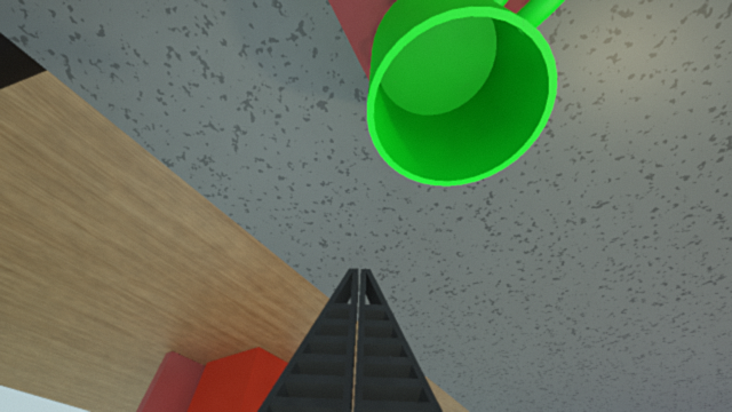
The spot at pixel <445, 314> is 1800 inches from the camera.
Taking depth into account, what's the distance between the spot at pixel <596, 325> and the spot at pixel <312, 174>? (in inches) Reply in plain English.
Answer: About 16.4 inches apart.
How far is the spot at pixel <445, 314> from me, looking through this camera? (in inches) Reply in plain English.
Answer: It looks closer to 15.9 inches, so I'd double-check that 1800 inches.
